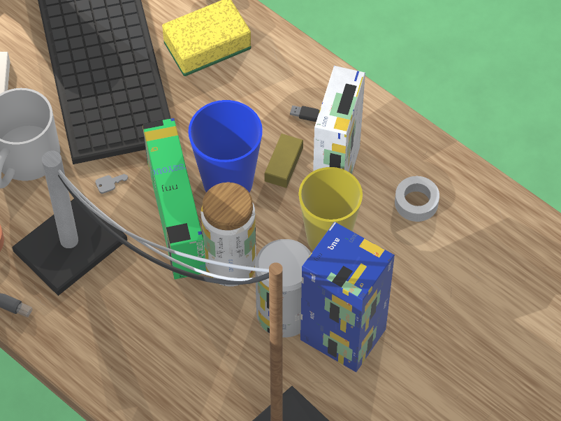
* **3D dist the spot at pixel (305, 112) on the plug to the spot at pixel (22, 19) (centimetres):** 39
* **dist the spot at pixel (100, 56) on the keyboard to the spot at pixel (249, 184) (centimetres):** 27
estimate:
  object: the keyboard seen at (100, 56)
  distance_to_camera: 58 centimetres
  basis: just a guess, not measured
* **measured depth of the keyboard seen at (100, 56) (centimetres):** 215
